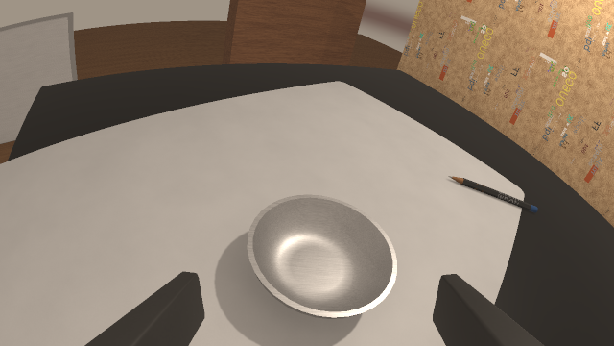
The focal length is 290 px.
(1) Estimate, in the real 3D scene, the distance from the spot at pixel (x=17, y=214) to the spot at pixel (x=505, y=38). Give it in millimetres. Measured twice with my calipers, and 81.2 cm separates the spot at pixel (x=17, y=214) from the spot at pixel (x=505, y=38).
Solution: 812 mm.
